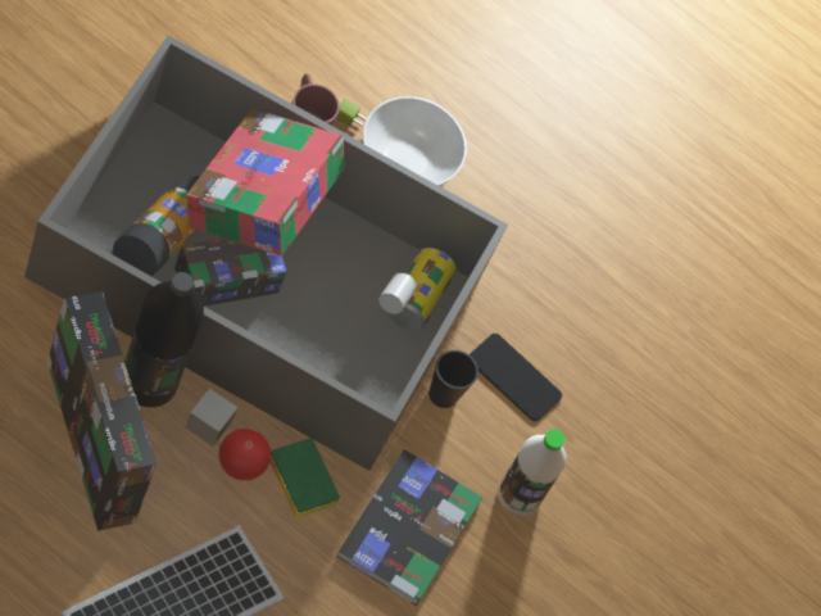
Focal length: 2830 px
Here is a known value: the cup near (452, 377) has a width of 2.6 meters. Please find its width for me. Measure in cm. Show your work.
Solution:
2.6 meters can't be right, so I'll go by the picture.
Distance ≈ 432.2 cm
Edges: (430, 397), (469, 357)
Span in the image = √((469 - 430)² + (397 - 357)²) = 56 px
True span = distance · span in the image / focal length = 432.2 · 56 / 2830 = 8.6 cm
